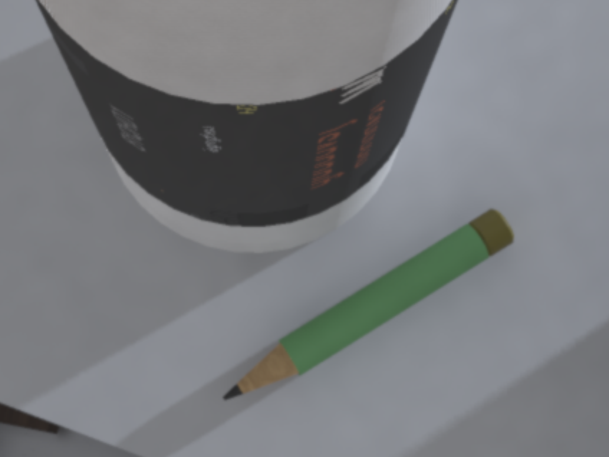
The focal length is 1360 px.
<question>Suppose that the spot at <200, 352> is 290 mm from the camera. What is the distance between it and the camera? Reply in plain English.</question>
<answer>The depth is 290 mm.</answer>
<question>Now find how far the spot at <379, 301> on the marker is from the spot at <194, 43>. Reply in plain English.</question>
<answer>138 mm</answer>
